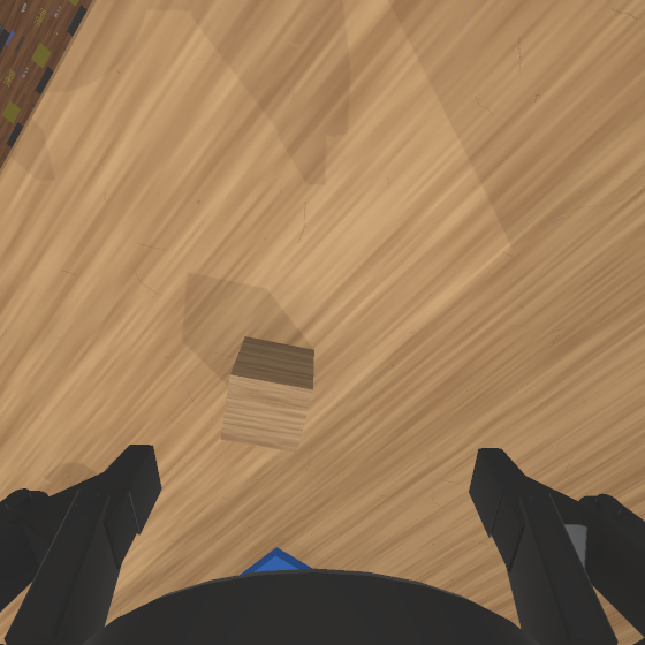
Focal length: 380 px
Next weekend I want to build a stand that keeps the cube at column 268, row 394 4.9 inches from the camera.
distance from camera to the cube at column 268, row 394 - 6 inches.
